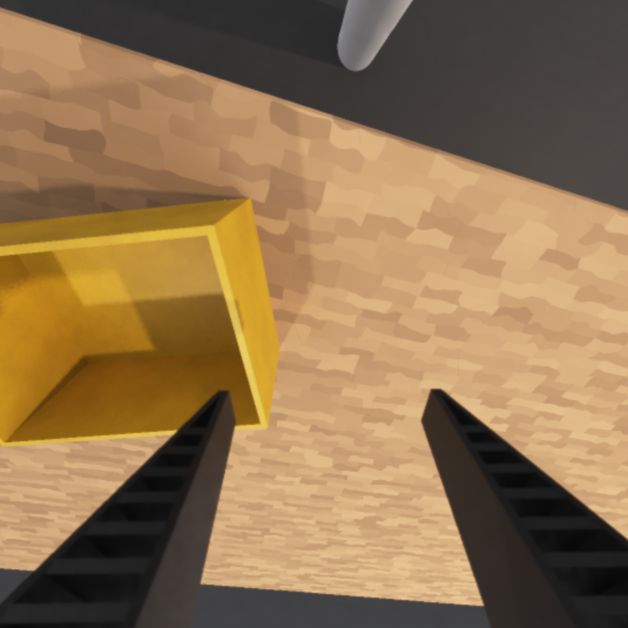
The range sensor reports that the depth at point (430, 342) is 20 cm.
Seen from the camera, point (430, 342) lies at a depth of 20 cm.
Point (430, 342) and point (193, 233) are 17.1 cm apart.
